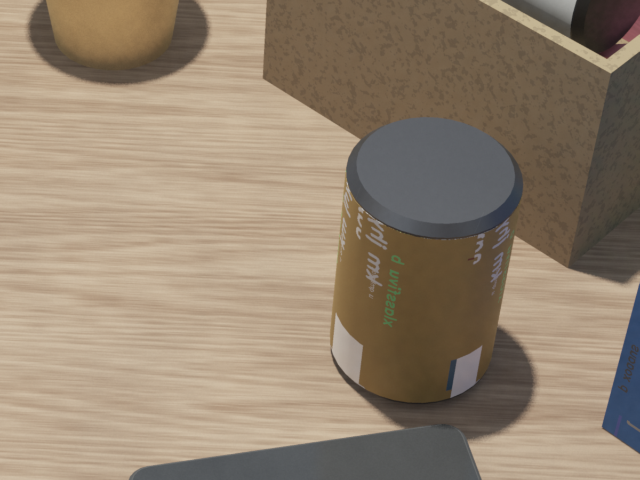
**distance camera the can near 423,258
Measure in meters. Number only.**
0.739

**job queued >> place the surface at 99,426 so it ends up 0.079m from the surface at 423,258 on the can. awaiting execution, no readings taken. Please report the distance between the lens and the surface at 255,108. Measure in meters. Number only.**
0.946

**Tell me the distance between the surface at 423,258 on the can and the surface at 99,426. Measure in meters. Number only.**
0.162

